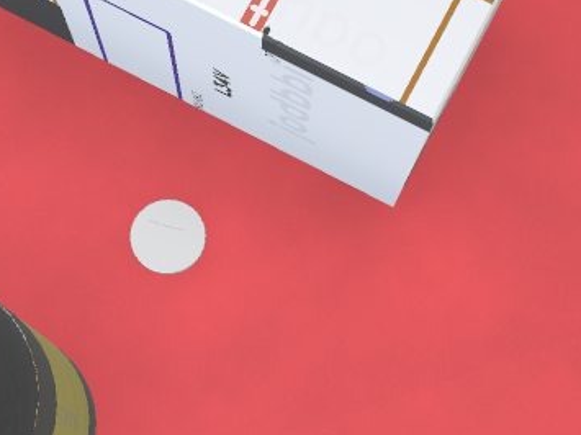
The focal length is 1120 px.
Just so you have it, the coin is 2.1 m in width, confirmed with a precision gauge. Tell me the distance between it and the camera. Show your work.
2.1 m can't be right, so I'll go by the picture.
Physical span ≈ 2.1 cm
Endpoints: (141, 262), (194, 210)
Apparent span = √((194 - 141)² + (262 - 210)²) = 74 px
Distance from the camera = focal length × physical span / apparent span = 1120 × 2.1 / 74 = 31.8 cm
